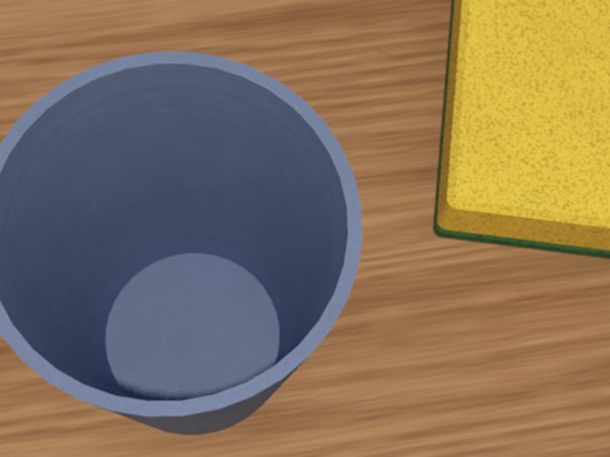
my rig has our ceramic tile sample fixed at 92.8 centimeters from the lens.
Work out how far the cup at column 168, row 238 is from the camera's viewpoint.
30.4 centimeters
